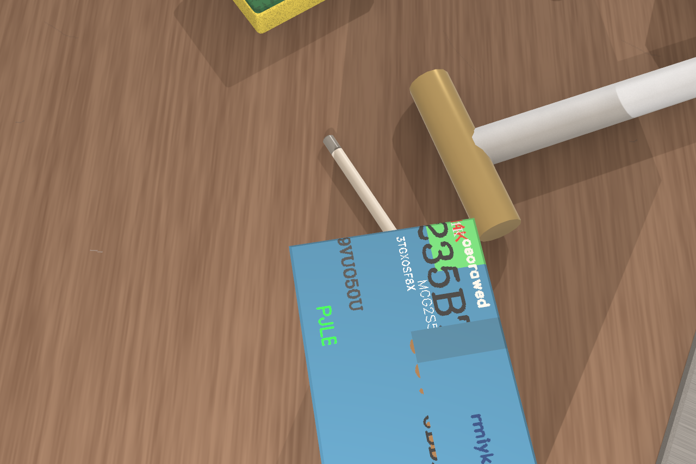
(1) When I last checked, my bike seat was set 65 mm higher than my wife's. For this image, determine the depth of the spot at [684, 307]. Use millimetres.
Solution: The camera is 443 mm from the spot at [684, 307].
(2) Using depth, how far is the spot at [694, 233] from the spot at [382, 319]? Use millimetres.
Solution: 313 mm or so.
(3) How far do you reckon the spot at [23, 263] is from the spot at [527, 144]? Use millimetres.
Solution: About 312 mm, straight-line.
